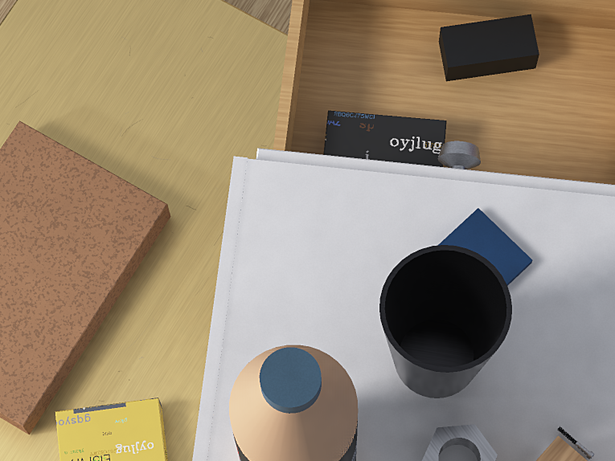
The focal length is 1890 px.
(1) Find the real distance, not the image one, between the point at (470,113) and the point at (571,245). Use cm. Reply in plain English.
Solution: approx 23.6 centimetres
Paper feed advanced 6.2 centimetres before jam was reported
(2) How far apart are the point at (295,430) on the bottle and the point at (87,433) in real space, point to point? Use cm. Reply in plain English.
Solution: Just about 63.8 centimetres.
